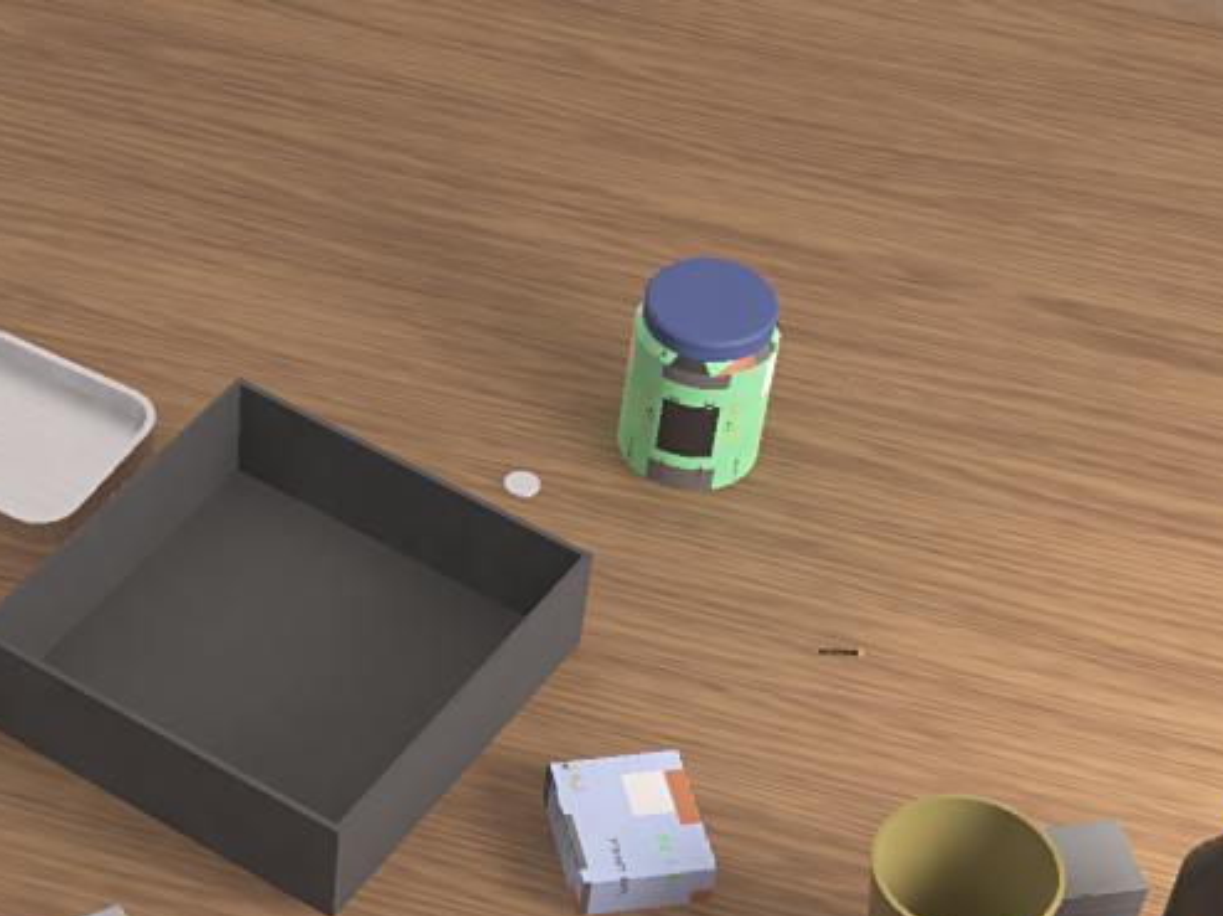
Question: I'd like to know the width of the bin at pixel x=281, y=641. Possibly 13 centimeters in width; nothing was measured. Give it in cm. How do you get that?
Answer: Distance from the camera ~ 179.1 cm
Edges: (84, 524), (482, 748)
Apparent size = sqrt((482 - 84)**2 + (748 - 524)**2) = 457 px
Focal length ~ 3410 px
True size = distance from the camera * apparent size / focal length = 179.1 * 457 / 3410 = 24.0 cm
